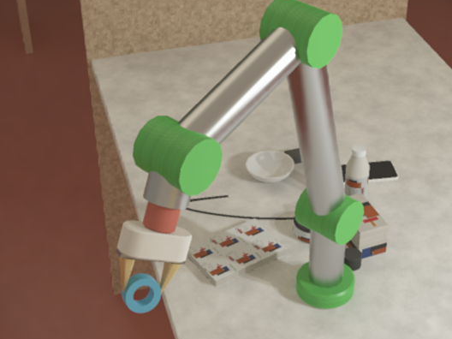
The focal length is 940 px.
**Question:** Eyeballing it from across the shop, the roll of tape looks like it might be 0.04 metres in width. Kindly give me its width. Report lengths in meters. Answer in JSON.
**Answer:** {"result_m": 0.05}

